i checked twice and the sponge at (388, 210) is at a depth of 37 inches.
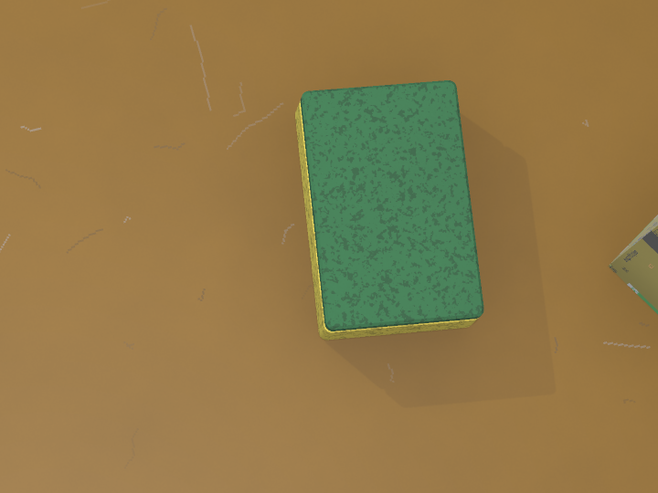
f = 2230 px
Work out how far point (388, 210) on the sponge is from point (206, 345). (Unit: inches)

3.8

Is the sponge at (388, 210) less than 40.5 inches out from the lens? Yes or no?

yes

